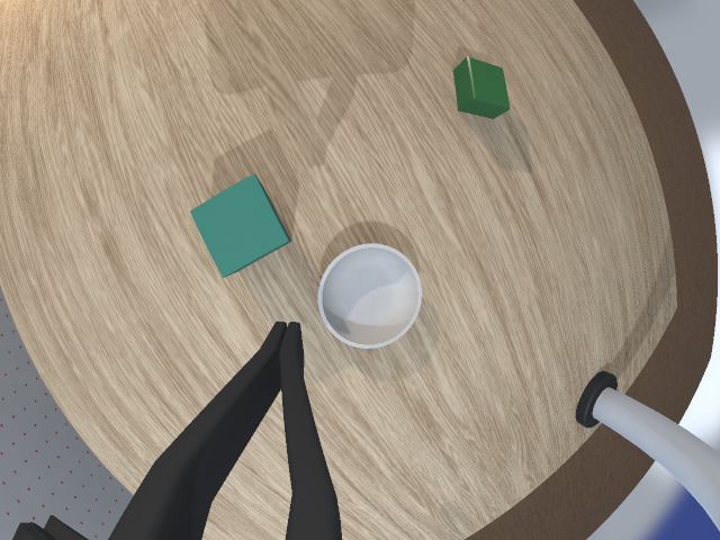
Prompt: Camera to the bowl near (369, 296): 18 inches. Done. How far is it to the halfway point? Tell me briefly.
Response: Going by the figure you gave, it's 9 inches.

